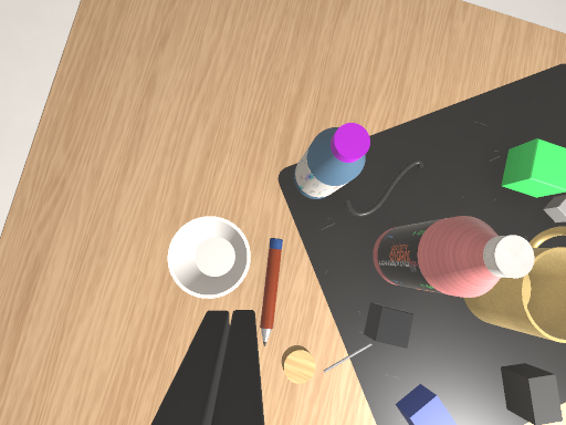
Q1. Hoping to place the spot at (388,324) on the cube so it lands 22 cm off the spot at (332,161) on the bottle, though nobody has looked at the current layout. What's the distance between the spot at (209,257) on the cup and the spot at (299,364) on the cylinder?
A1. It comes to 14.9 cm.

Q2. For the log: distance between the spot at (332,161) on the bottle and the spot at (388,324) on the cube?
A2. They're about 19.4 cm apart.

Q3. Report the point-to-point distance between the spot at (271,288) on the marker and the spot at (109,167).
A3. It's about 22.3 cm.

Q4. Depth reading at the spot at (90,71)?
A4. I'd estimate 43.7 cm.

